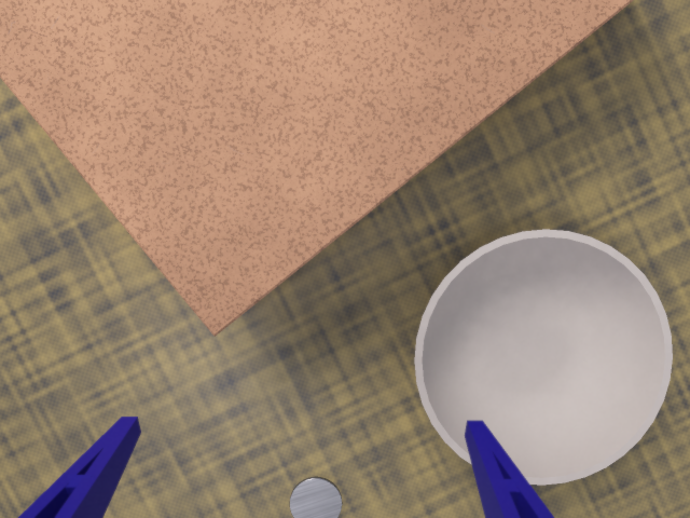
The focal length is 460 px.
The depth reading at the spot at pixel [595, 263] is 19 cm.
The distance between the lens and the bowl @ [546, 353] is 21 cm.
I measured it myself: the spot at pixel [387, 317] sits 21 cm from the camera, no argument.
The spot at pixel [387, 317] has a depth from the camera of 21 cm.
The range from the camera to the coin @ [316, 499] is 21 cm.
